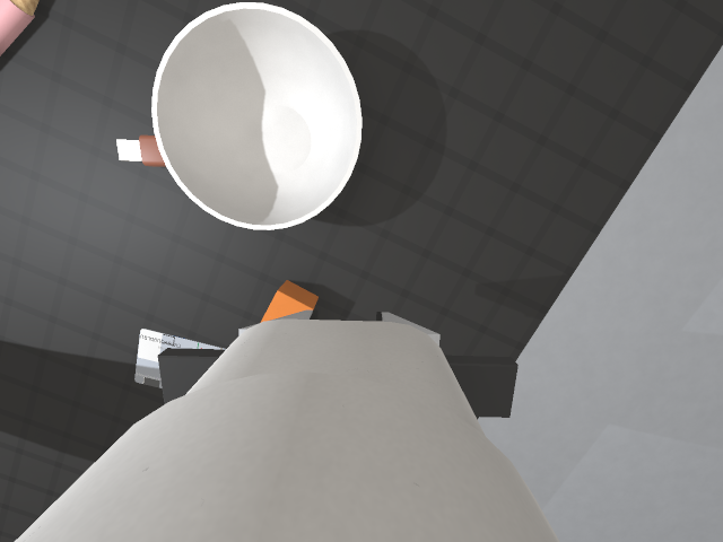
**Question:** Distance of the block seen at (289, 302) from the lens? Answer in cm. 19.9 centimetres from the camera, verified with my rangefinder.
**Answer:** 19.9 cm

